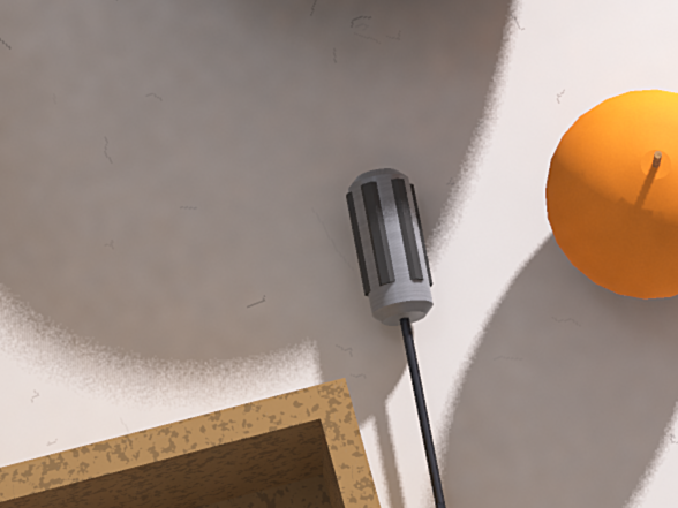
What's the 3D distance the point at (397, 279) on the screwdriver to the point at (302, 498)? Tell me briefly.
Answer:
Approximately 8 centimeters.
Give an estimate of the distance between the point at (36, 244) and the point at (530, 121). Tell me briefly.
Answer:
~17 centimeters
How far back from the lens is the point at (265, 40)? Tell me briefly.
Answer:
Close to 147 centimeters.
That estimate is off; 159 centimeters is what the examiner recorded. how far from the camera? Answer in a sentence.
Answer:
It's 159 centimeters away.
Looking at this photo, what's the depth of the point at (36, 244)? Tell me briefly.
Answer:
157 centimeters.
